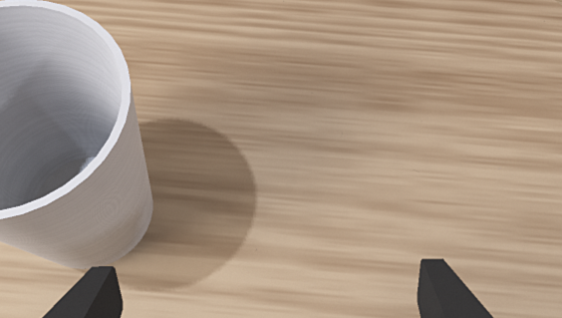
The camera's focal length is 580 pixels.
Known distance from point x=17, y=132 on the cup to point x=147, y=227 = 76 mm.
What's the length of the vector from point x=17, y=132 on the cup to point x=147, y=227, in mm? 76 mm
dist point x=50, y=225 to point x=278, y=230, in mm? 120 mm
